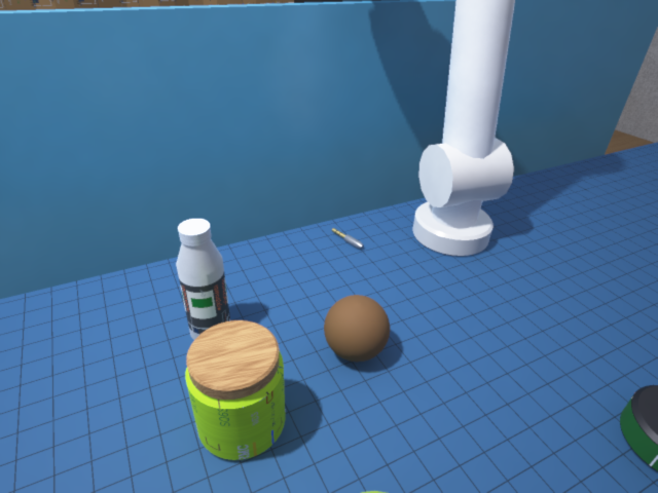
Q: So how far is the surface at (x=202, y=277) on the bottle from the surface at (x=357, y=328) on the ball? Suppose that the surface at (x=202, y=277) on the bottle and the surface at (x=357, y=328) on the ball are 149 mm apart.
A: I'll go with the given 149 mm.
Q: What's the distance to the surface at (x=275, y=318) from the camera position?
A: The camera is 492 mm from the surface at (x=275, y=318).
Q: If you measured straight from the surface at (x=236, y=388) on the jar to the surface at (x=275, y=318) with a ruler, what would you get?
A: 183 mm
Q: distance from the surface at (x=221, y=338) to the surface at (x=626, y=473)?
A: 343 mm
